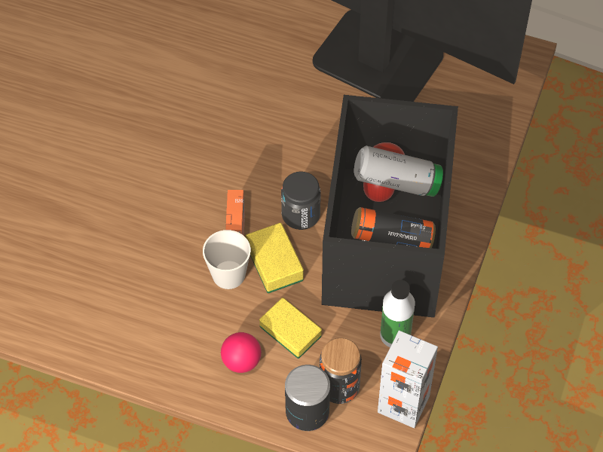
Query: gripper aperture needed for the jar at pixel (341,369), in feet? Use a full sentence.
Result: The jar at pixel (341,369) measures 0.2 feet across.
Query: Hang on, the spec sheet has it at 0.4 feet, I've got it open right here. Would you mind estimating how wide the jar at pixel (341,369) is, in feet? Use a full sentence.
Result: The span of the jar at pixel (341,369) from edge to edge is 0.4 feet.
